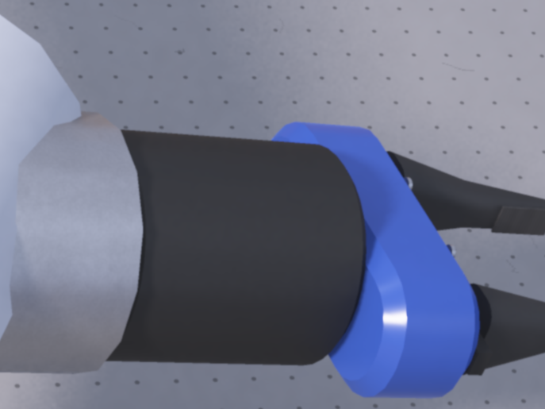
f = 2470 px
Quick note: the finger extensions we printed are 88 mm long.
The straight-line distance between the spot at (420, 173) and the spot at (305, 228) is 88 mm.
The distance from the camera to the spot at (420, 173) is 798 mm.
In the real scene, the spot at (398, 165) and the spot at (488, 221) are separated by 41 mm, point to point.
